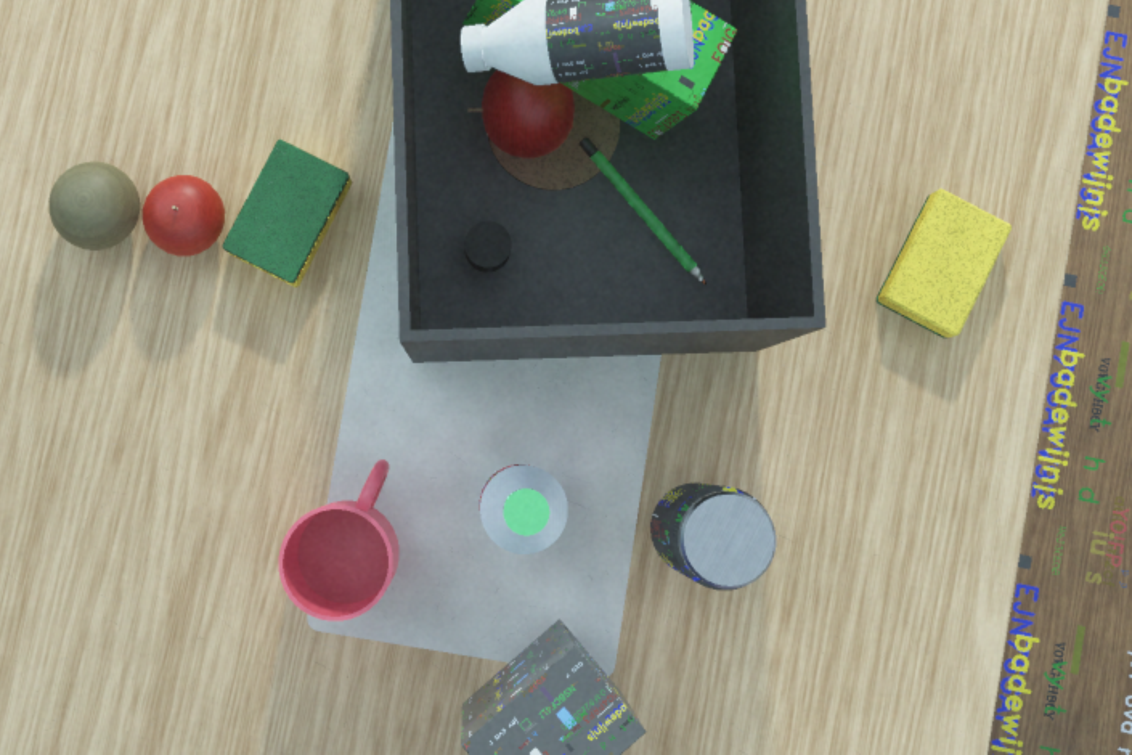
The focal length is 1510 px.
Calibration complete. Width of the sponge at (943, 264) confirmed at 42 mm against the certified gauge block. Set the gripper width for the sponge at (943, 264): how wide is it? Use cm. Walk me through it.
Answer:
Physical span = 4.2 cm (your figure)
Answer: 4.2 cm
